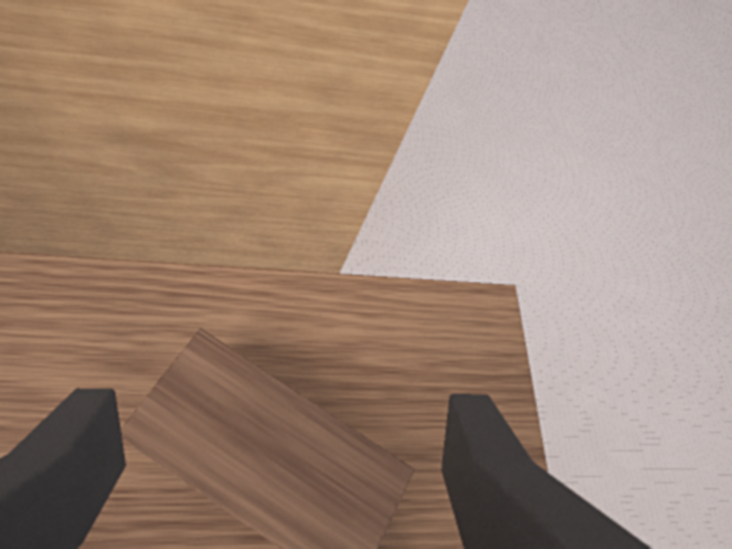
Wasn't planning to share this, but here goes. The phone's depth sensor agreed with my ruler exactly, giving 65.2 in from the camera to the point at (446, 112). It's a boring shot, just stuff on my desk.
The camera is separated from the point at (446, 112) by 65.2 in.
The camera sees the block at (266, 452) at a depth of 7.6 in.
